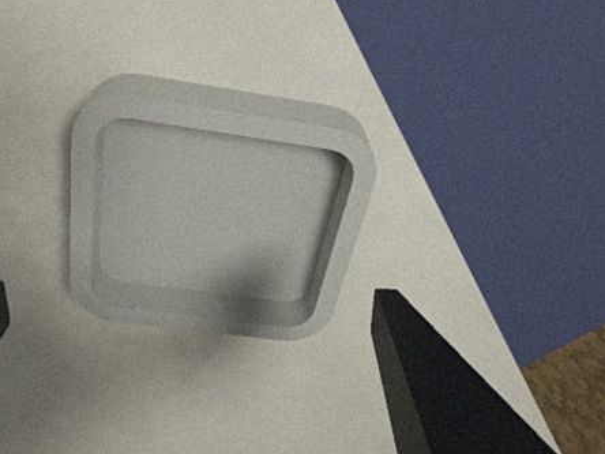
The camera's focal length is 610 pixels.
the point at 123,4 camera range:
17.6 centimetres
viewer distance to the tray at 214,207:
21.4 centimetres
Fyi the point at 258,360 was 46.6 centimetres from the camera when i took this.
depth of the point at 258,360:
46.6 centimetres
